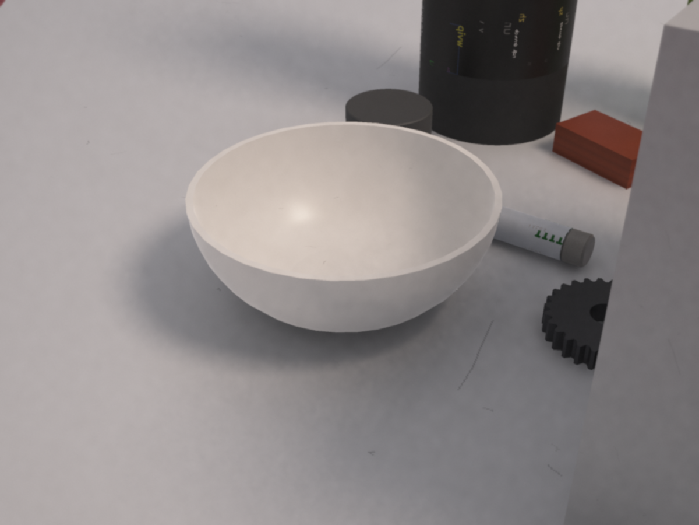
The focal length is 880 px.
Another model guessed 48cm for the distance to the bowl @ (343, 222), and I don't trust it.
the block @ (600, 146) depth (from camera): 47.1cm
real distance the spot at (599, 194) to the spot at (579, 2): 32cm
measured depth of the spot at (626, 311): 21.8cm
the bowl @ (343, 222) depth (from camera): 42.3cm
